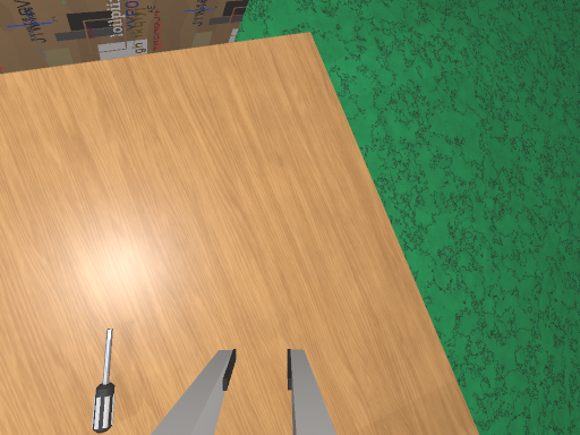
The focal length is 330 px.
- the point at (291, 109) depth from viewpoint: 49 cm
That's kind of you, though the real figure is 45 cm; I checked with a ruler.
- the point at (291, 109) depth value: 45 cm
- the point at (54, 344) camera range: 30.6 cm
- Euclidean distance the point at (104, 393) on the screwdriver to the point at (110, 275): 10.6 cm
